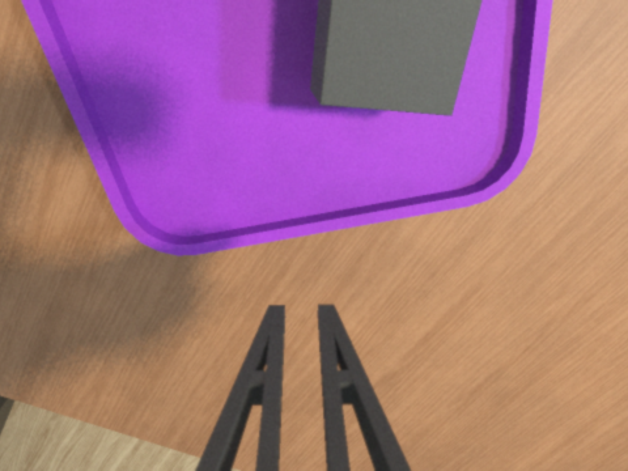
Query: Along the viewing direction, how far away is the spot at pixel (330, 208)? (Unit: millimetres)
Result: Approx. 191 millimetres.
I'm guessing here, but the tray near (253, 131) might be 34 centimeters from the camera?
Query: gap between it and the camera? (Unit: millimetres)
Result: Approx. 171 millimetres.
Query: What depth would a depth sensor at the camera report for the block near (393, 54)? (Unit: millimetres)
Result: Approx. 119 millimetres.
